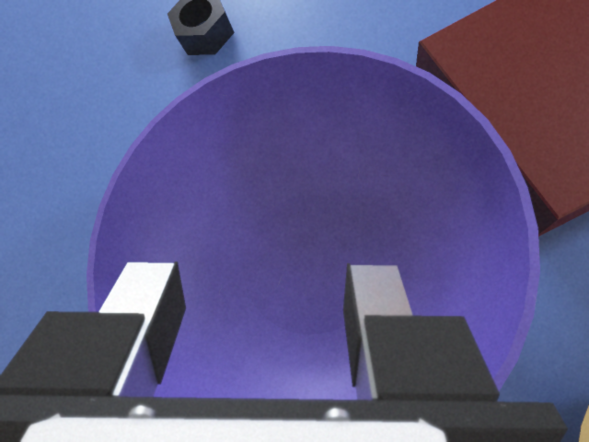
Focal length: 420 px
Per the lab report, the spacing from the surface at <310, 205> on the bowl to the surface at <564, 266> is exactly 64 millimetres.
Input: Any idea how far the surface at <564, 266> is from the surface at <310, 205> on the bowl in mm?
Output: 64
